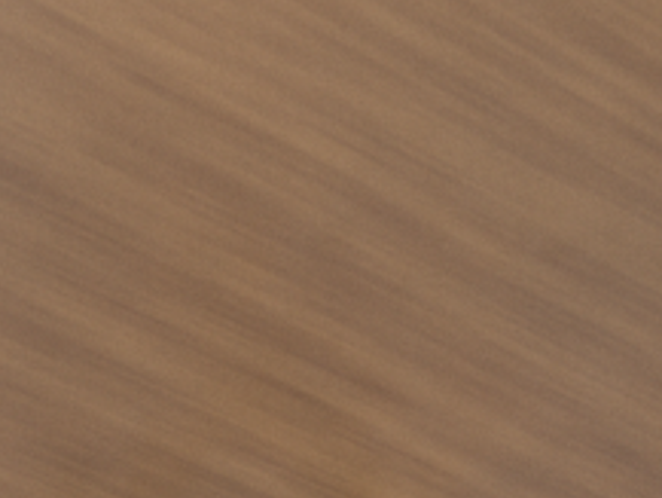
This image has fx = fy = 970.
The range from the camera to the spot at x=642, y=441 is 7 inches.
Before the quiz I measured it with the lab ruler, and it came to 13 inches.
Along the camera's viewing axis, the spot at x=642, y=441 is 13 inches out.
